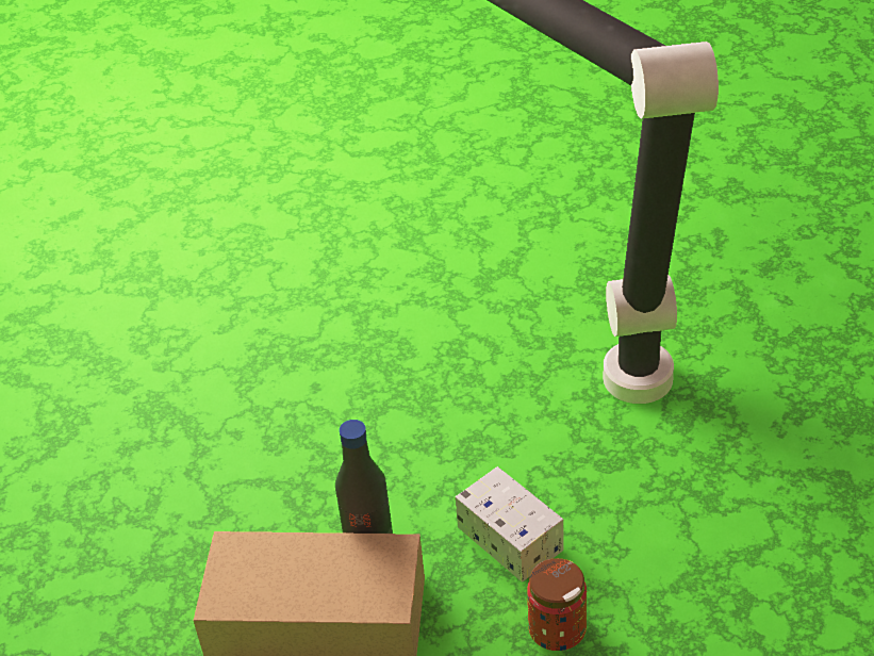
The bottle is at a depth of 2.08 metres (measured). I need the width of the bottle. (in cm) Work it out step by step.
Distance ≈ 208.0 cm (from the question)
Opposite edges: (335, 481), (383, 474)
Size in pixels = √((383 - 335)² + (481 - 474)²) = 49 px
Focal length ≈ 1510 px
True size = distance · size in pixels / focal length = 208.0 · 49 / 1510 = 6.7 cm
